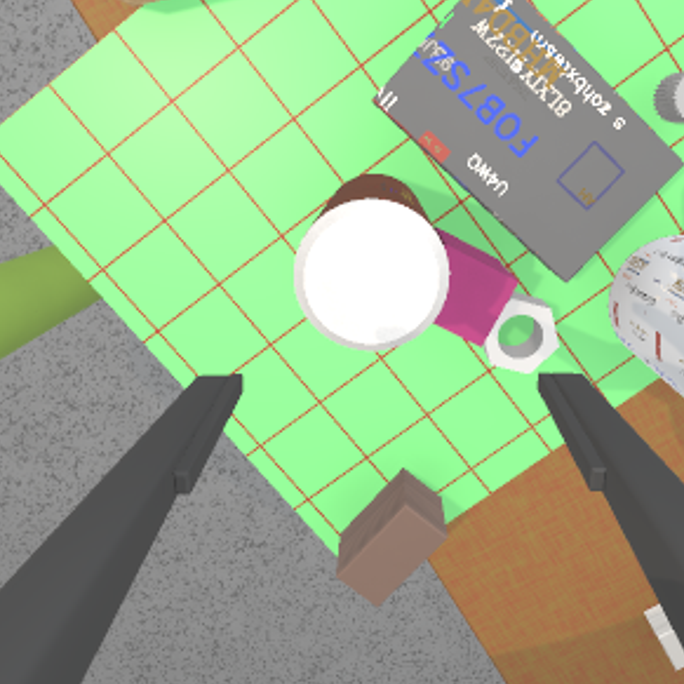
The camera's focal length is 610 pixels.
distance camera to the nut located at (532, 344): 33.7 centimetres.
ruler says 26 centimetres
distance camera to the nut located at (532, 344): 26 centimetres.
